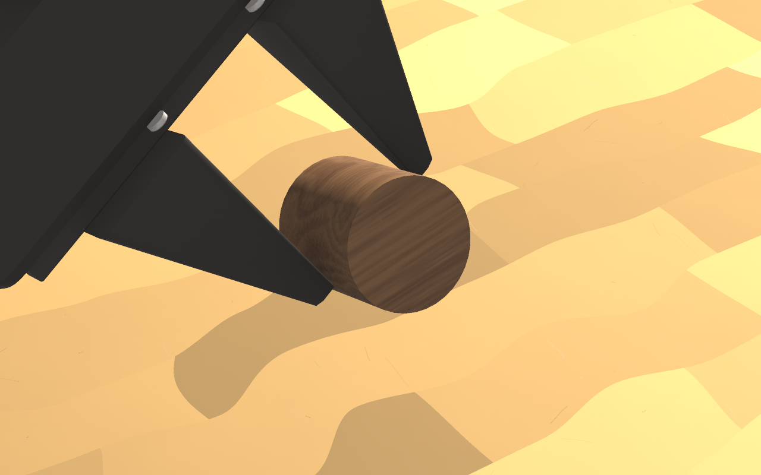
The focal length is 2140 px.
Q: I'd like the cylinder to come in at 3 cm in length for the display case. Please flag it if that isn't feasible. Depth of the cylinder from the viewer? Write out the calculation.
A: Actual size ≈ 4.7 cm
Opposite edges: (282, 206), (466, 261)
Apparent size = √((466 − 282)² + (261 − 206)²) = 192 px
Distance from the camera = focal length × actual size ÷ apparent size = 2140 × 4.7 ÷ 192 = 52.4 cm
